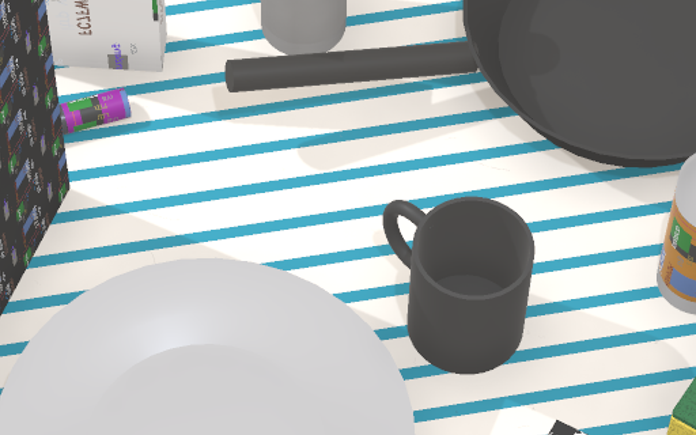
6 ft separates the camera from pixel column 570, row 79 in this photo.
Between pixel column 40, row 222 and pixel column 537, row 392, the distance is 1.1 ft.
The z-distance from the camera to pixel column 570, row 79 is 6 ft.
